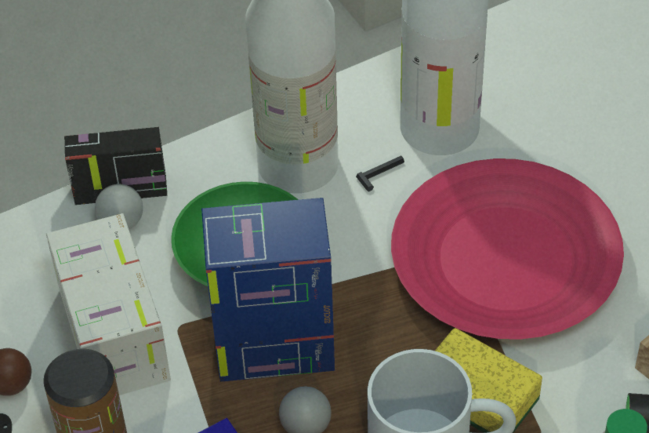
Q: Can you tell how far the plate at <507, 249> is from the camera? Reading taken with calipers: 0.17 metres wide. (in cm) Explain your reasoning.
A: True span = 17.0 cm (from the question)
Endpoints: (391, 249), (623, 249)
Span in pixels = 623 − 391 = 232 px
Focal length ≈ 1700 px
Depth = focal length × true span / span in pixels = 1700 × 17.0 / 232 = 124.6 cm
